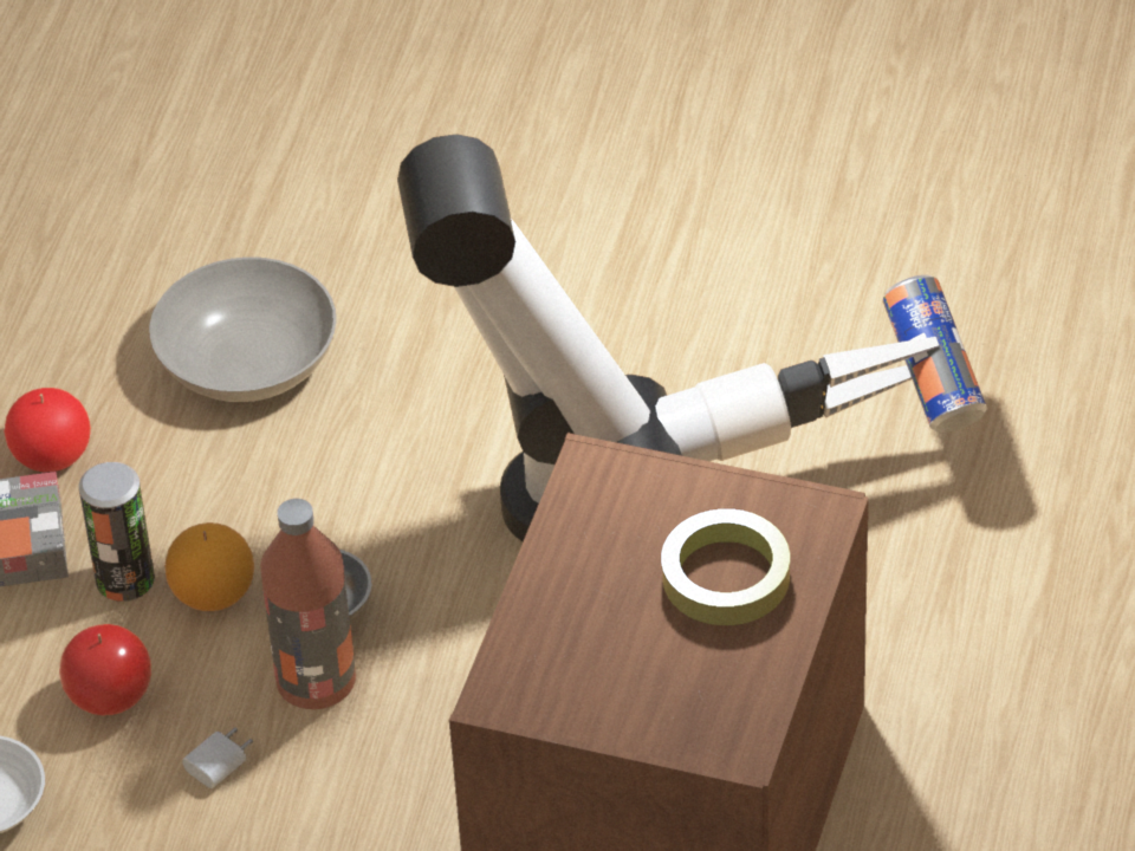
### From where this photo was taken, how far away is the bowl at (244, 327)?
13.5 feet

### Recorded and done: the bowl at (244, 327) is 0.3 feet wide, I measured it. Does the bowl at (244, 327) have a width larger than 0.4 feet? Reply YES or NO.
NO

